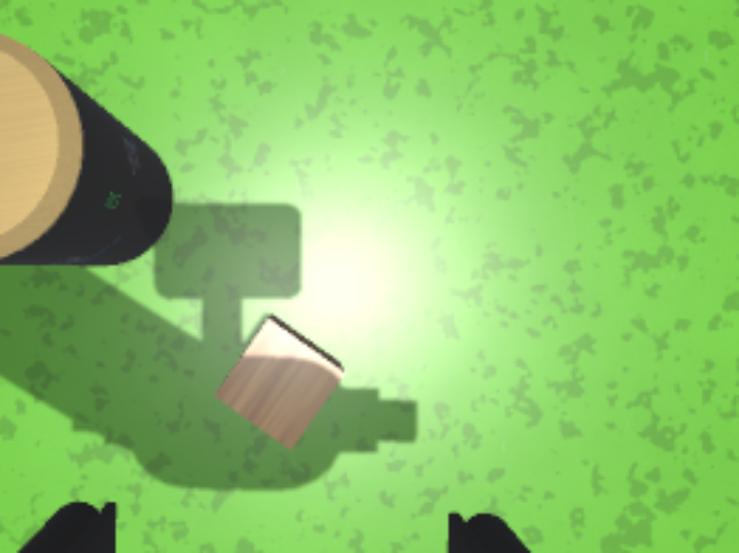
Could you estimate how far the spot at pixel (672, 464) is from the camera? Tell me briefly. About 31 cm from the camera.
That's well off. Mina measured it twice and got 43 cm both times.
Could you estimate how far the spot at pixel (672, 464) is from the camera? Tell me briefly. The depth is 43 cm.
